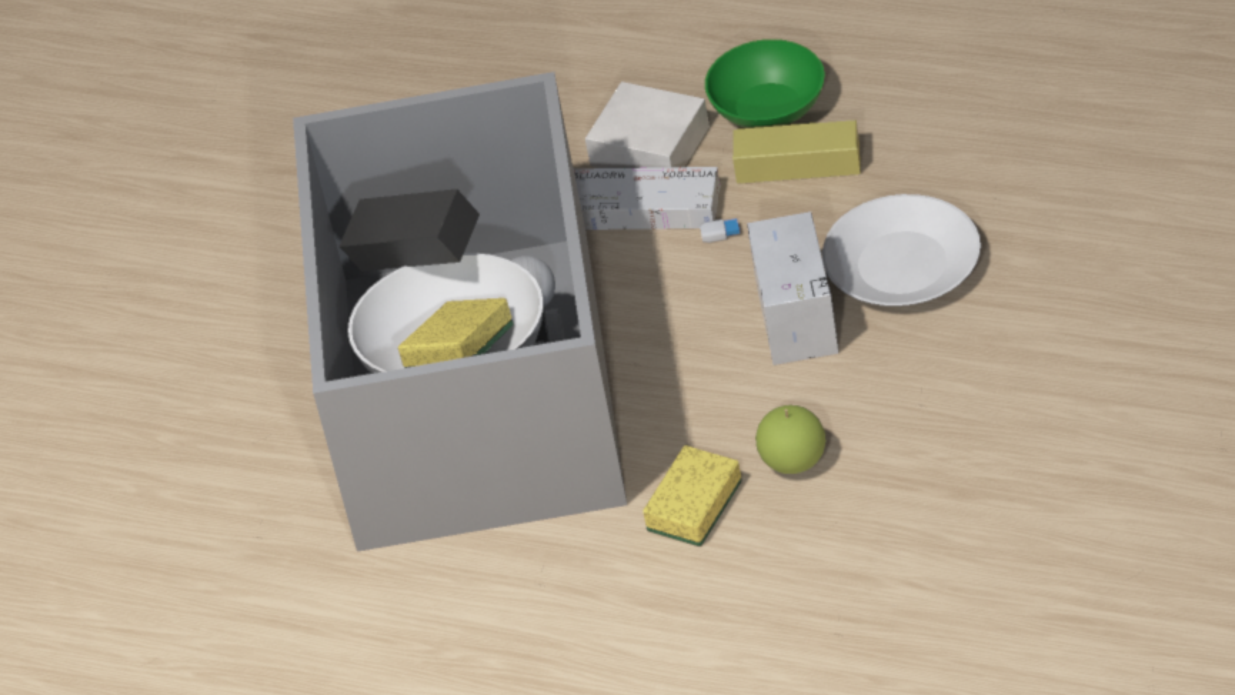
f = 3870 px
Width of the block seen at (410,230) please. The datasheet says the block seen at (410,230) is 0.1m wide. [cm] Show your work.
Physical size ≈ 10.0 cm (given)
No estimate is needed, so the answer is 10.0 cm.
